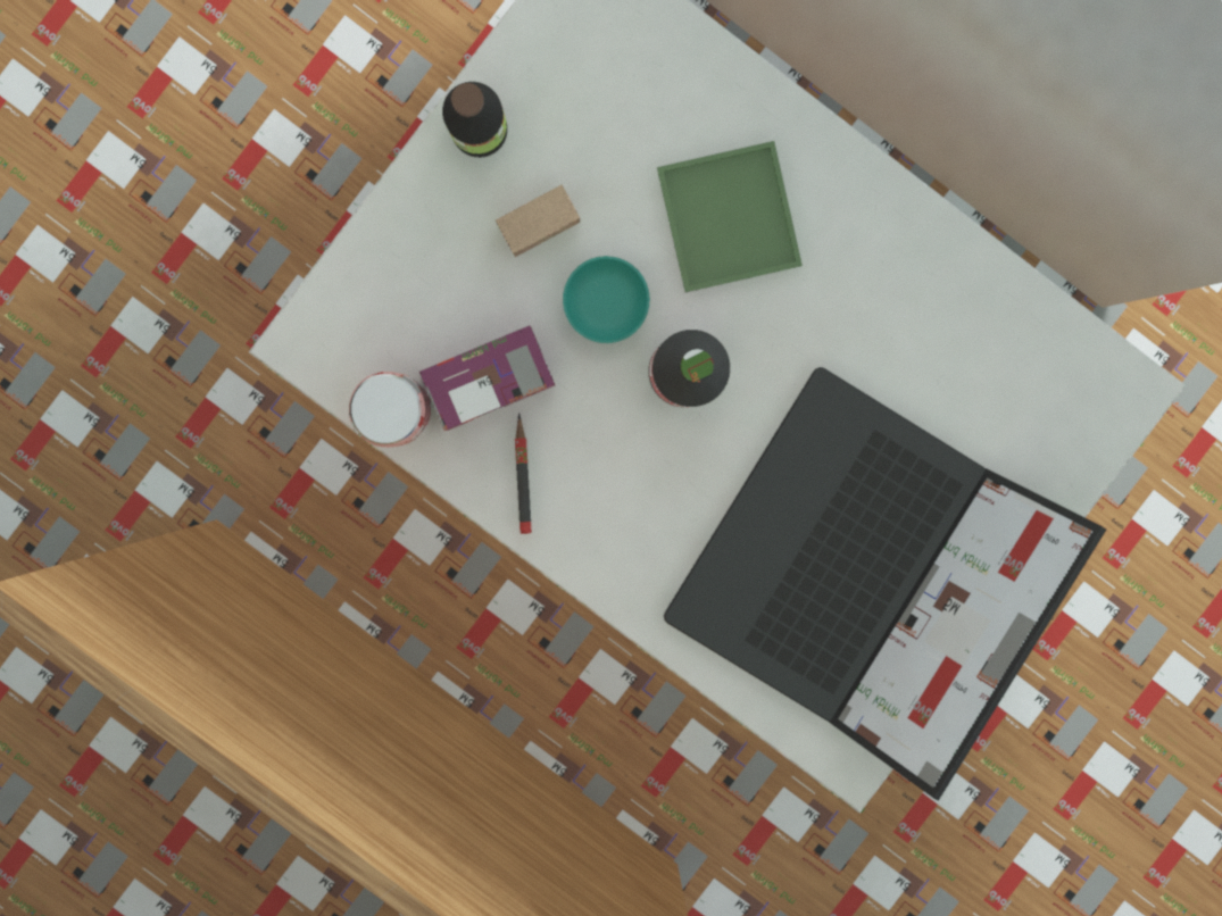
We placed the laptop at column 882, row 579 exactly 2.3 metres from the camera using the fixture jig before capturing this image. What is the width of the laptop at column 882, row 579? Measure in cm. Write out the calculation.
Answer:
Distance ≈ 230.0 cm (from the question)
Edge pixels: (740, 490), (1022, 665)
Size in pixels = √((1022 − 740)² + (665 − 490)²) = 332 px
Focal length ≈ 2250 px
True size = distance × size in pixels ÷ focal length = 230.0 × 332 ÷ 2250 = 33.9 cm
